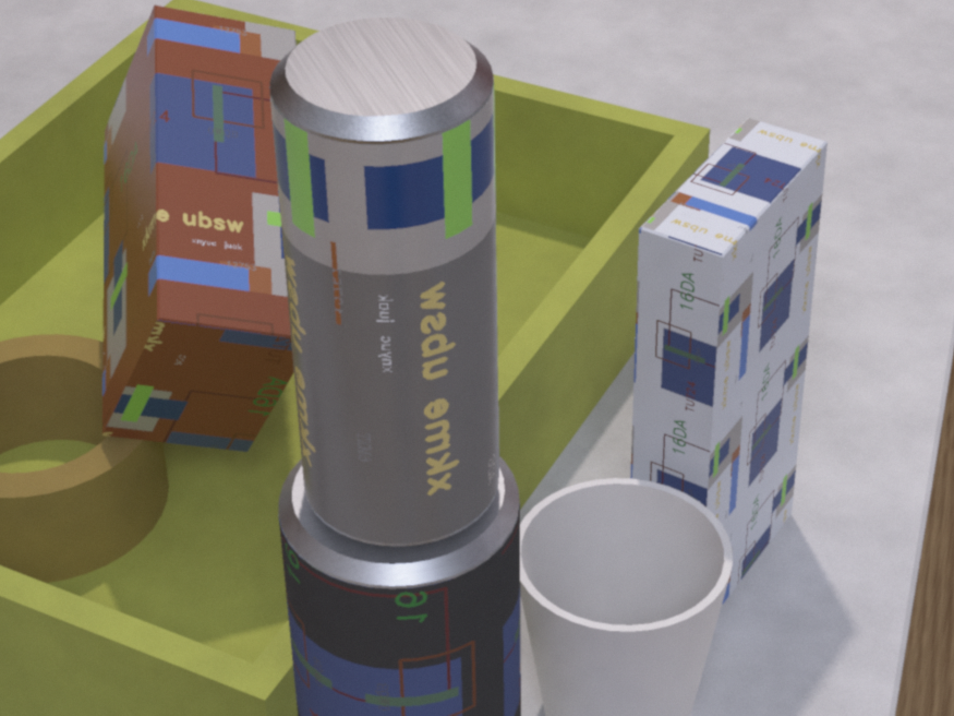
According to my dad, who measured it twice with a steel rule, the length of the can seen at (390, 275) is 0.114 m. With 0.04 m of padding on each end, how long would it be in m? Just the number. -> 0.194
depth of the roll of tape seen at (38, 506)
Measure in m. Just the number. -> 0.711
